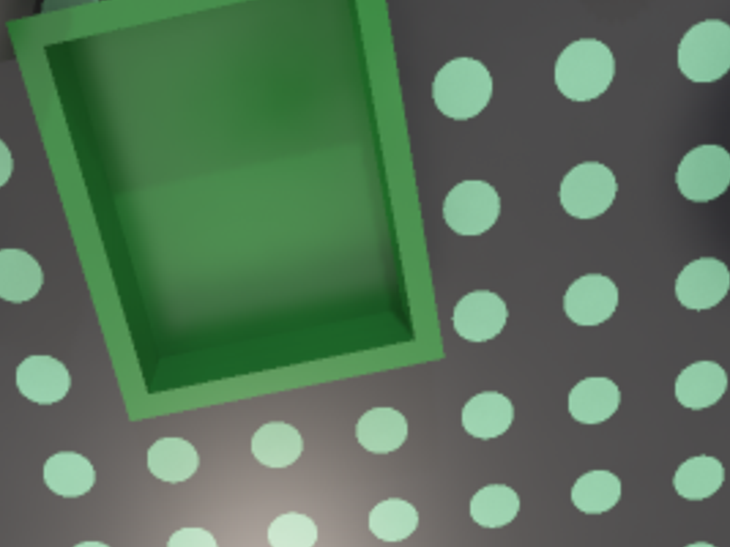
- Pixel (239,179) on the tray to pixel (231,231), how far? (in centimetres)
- 1.7 cm
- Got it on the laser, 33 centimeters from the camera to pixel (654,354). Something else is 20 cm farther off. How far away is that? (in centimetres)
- 53 cm
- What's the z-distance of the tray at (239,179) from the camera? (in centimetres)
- 29.3 cm
